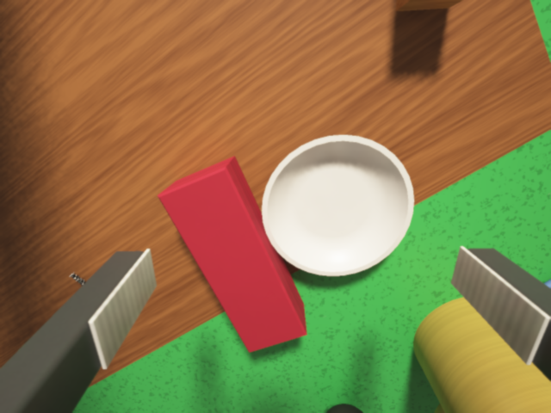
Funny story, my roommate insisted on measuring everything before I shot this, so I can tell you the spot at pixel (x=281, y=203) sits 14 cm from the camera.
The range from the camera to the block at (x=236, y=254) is 12.8 cm.
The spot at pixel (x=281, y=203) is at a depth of 14 cm.
